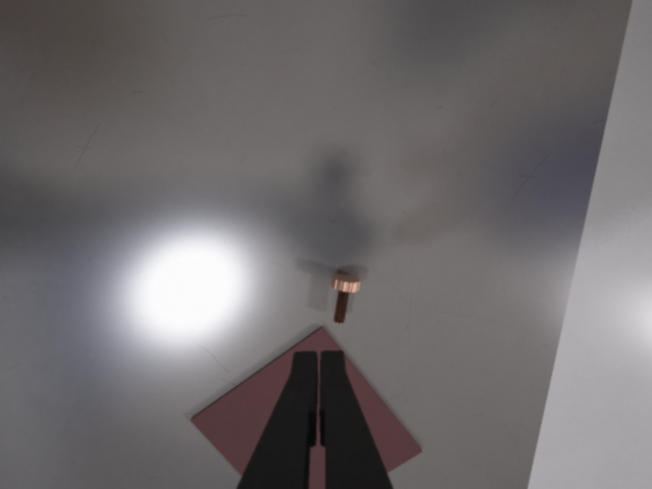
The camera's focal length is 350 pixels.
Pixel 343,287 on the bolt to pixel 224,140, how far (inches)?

~3.6 in

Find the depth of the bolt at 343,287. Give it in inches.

~6.6 in

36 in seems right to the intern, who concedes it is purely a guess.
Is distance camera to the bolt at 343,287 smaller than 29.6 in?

Yes

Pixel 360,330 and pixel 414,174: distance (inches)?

~3.4 in

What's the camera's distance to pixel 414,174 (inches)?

~6.7 in

